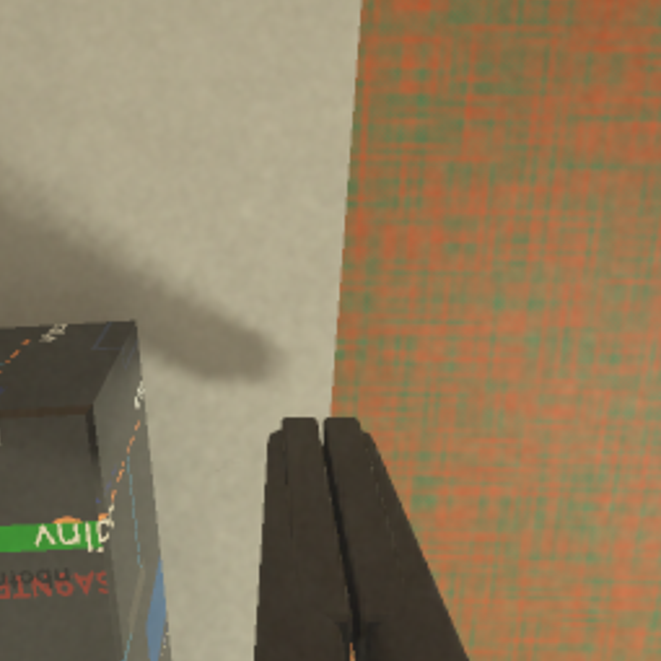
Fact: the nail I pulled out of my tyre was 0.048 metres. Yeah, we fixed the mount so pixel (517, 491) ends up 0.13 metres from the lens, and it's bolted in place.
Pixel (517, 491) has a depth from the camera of 0.13 metres.
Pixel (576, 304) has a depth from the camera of 0.119 metres.
